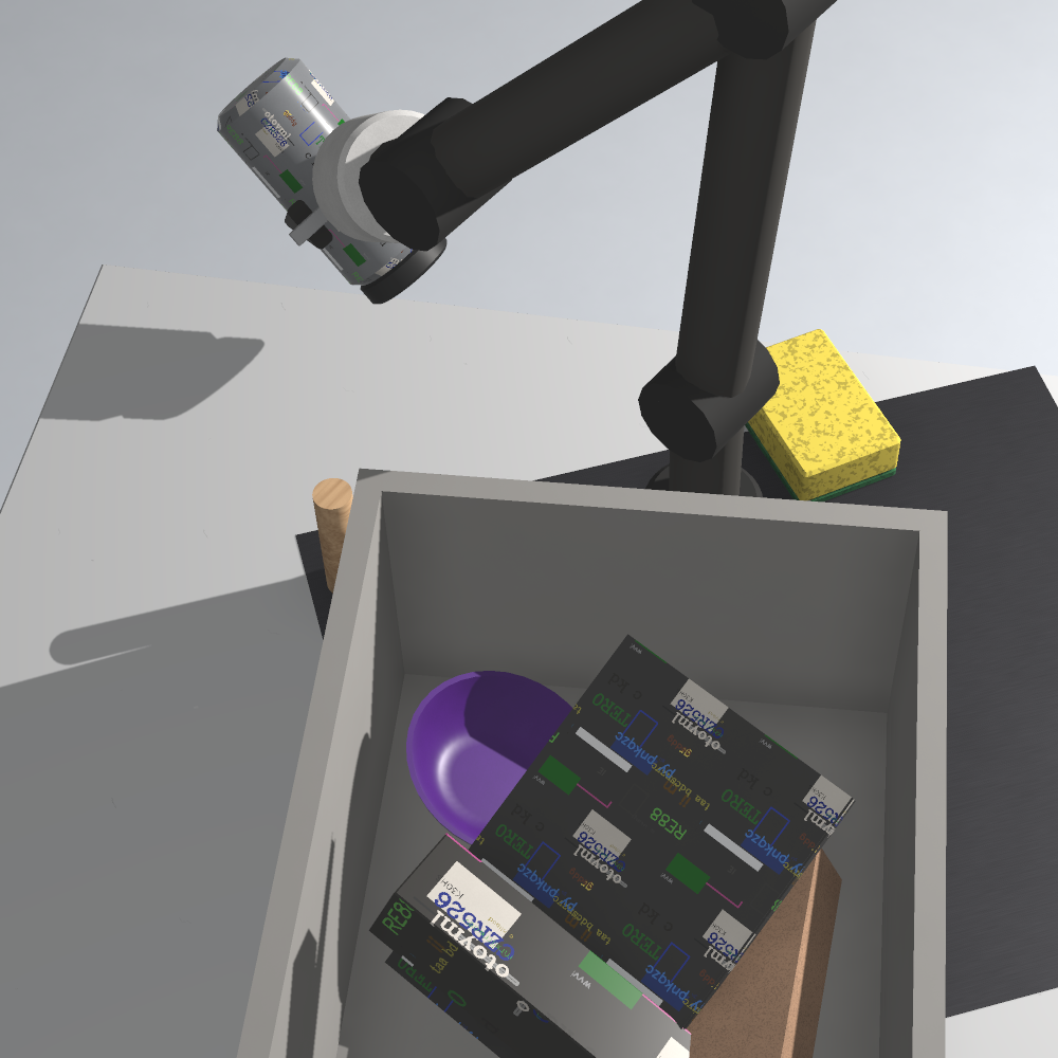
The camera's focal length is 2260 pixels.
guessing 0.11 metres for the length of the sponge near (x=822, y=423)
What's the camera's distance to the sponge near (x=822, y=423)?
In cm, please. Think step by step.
True size ~ 10.6 cm
Endpoints: (766, 347), (858, 486)
Size in the image = sqrt((858 - 766)**2 + (486 - 347)**2) = 167 px
Depth = focal length * true size / size in the image = 2260 * 10.6 / 167 = 143.4 cm
